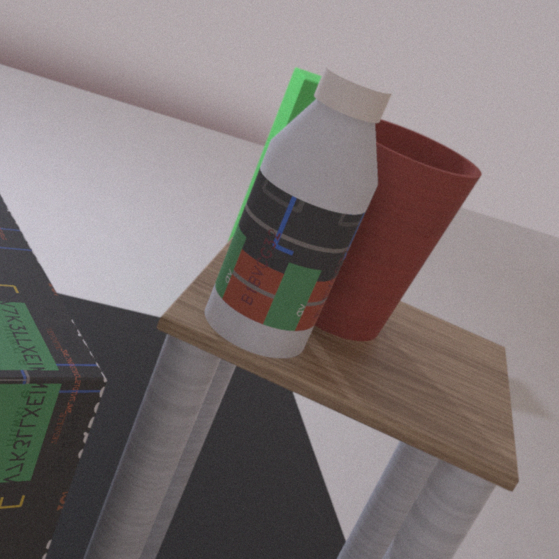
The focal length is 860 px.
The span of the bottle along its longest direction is 129 mm.
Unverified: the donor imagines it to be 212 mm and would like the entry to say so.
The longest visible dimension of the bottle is 129 mm.
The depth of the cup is 399 mm.
